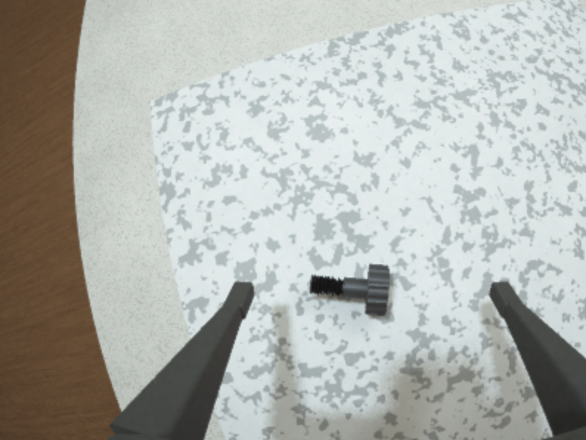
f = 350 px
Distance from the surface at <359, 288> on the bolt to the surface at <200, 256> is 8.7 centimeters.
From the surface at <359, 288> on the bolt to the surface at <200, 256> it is 8.7 centimeters.
